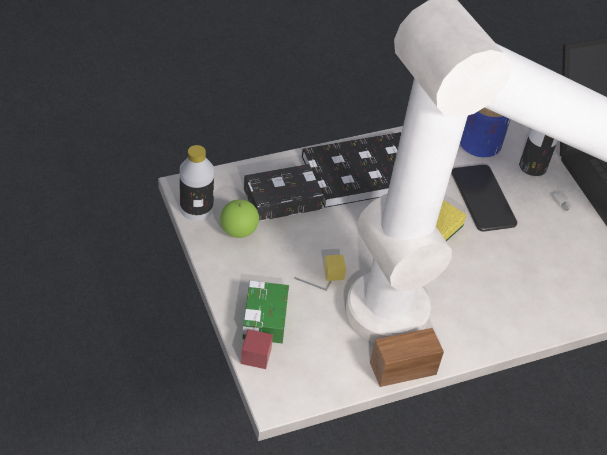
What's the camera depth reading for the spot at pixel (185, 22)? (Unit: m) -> 3.58 m.
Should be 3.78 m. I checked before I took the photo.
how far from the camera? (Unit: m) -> 3.78 m.
